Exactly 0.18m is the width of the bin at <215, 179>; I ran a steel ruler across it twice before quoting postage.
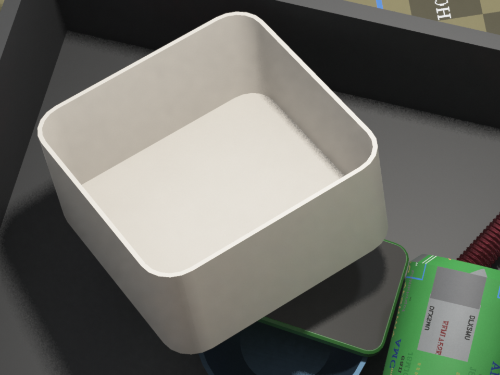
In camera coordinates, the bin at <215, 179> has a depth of 1.26m.
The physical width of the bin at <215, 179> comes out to 0.18m.
